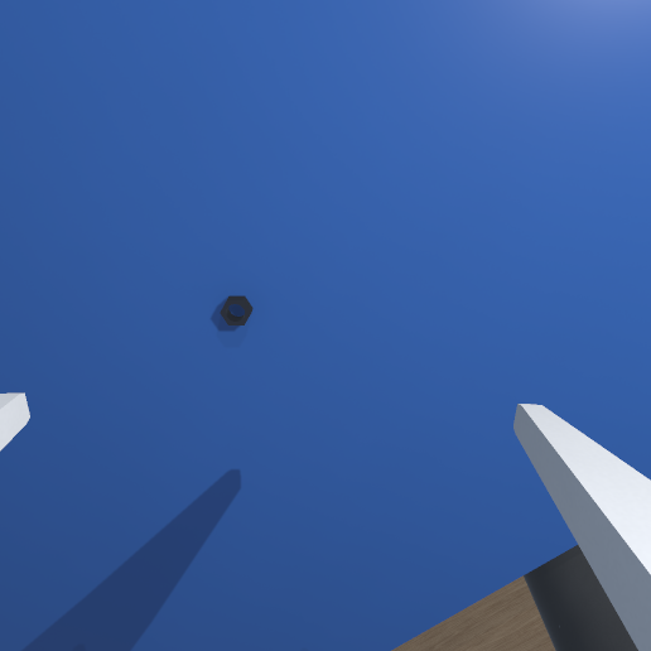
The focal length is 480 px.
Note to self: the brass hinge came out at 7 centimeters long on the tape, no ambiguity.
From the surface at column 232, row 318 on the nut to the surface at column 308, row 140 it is 7 centimeters.
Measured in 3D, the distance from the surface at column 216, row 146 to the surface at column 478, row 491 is 17 centimeters.
